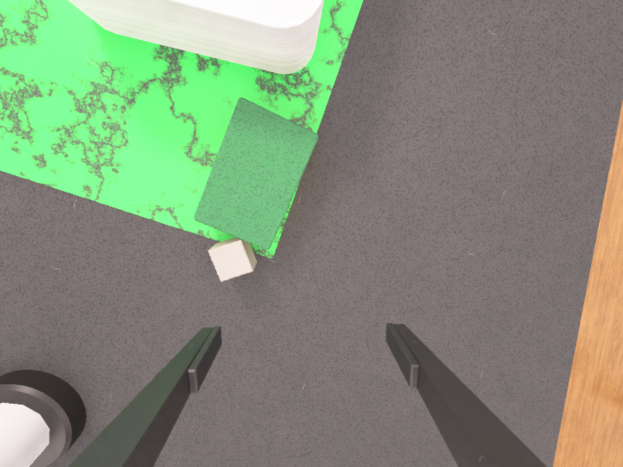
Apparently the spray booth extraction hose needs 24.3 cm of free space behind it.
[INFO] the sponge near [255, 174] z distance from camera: 20.4 cm
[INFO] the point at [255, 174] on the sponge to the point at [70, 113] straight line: 14.8 cm
